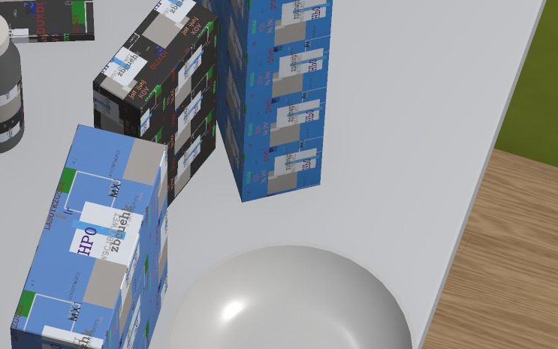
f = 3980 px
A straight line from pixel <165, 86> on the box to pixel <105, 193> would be 0.11 m long.
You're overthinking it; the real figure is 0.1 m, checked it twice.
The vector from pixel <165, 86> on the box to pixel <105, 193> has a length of 0.1 m.
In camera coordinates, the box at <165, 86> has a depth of 2.42 m.
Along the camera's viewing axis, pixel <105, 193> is 2.35 m out.
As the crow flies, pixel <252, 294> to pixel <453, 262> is 0.83 m.
